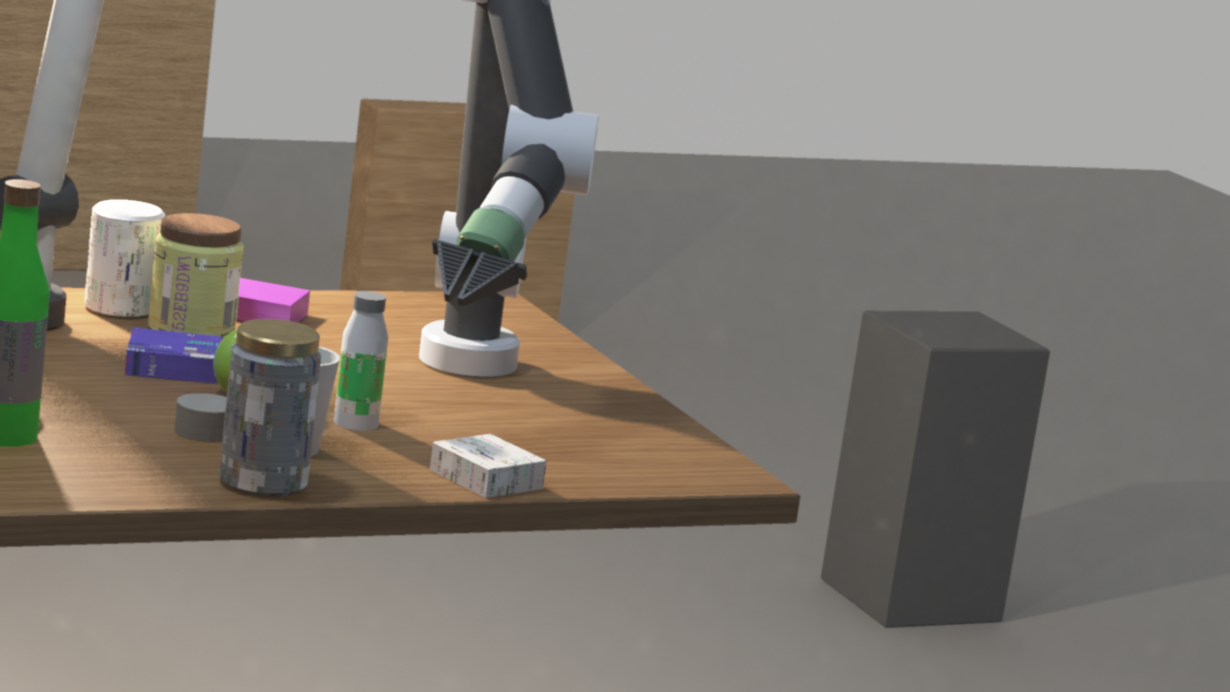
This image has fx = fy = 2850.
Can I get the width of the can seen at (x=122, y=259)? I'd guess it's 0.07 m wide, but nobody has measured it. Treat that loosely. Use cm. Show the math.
Depth ≈ 293.6 cm
Edge pixels: (88, 256), (153, 262)
Apparent size = √((153 − 88)² + (262 − 256)²) = 65 px
Real size = depth × apparent size / focal length = 293.6 × 65 / 2850 = 6.7 cm
